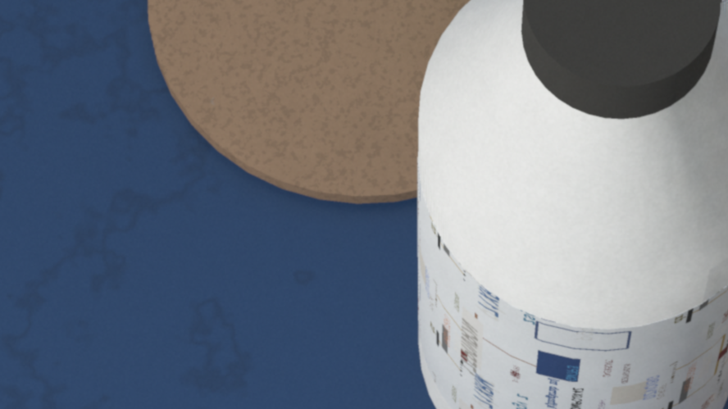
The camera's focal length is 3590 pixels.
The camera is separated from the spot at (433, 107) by 58.5 cm.
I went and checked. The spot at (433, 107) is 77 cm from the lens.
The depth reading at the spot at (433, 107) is 77 cm.
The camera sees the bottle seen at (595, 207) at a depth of 74.5 cm.
